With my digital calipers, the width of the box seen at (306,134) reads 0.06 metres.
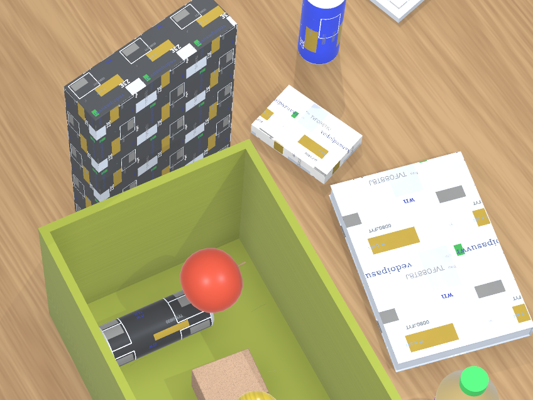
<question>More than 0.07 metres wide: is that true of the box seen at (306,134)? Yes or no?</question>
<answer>No</answer>
